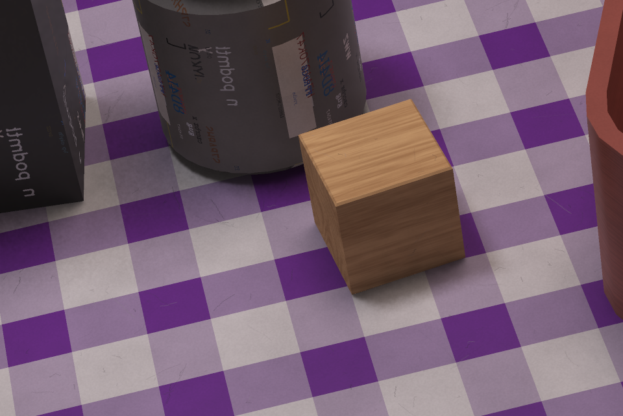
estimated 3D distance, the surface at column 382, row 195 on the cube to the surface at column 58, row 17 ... 16.9 centimetres.
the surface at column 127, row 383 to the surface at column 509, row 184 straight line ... 16.6 centimetres.
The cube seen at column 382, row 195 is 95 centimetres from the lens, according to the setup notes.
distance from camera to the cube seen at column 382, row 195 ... 95 centimetres.
